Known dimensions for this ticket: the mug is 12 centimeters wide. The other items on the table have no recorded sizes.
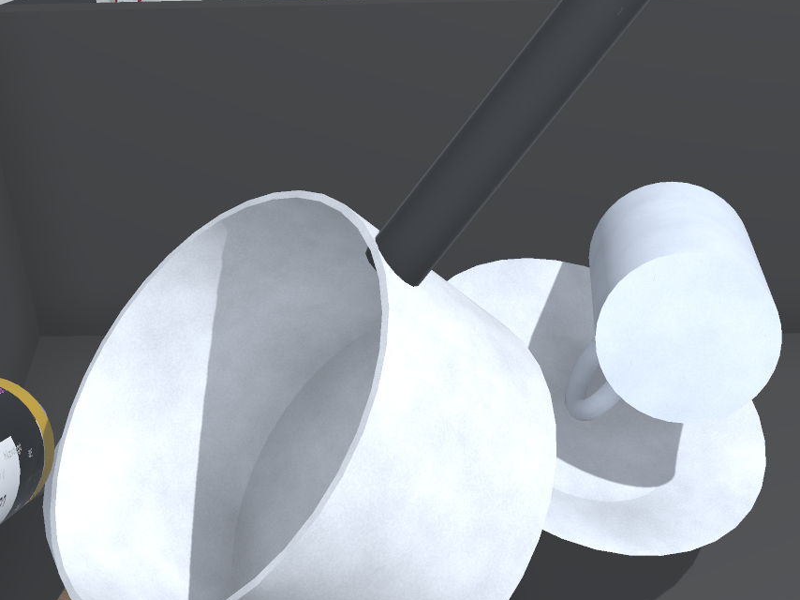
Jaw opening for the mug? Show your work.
Physical span = 12.0 cm (from the question)
No estimate is needed, so the answer is 12.0 cm.
